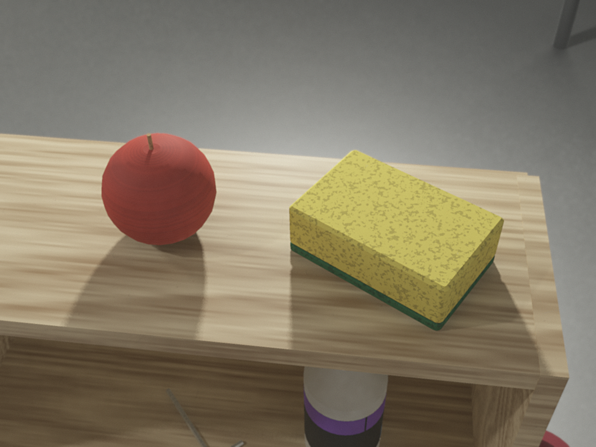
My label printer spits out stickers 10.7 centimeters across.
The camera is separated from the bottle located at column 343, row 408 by 50.1 centimeters.
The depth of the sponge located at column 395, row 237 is 40.5 centimeters.
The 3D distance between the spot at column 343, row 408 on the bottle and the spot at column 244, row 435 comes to 12.3 centimeters.
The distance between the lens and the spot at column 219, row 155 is 51.4 centimeters.
